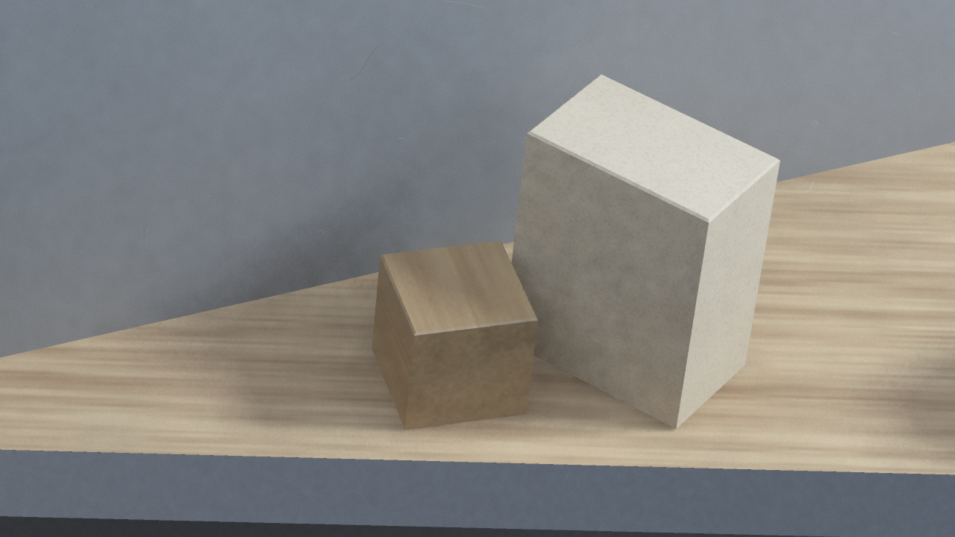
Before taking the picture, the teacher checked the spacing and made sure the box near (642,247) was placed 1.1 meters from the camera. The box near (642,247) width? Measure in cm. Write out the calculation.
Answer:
Depth = 110.0 cm, as given
Endpoints: (519, 194), (754, 307)
Size in the image = sqrt((754 - 519)**2 + (307 - 194)**2) = 261 px
Focal length ~ 3760 px
Real size = depth * size in the image / focal length = 110.0 * 261 / 3760 = 7.6 cm
